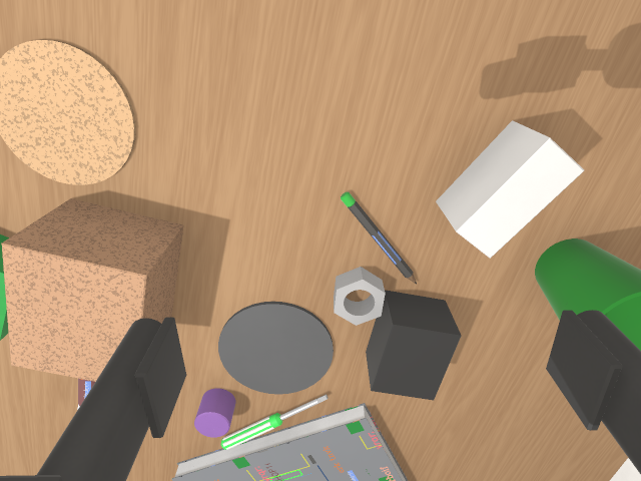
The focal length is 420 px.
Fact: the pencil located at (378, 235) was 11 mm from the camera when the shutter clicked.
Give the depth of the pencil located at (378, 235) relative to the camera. That 11 mm doesn't fit this picture. I'd estimate 324 mm.
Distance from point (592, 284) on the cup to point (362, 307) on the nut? Approx. 164 mm
